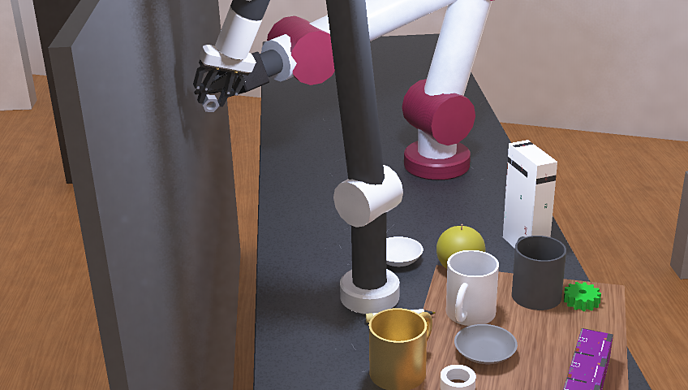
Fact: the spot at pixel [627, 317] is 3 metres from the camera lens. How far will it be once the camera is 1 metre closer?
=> 2 metres
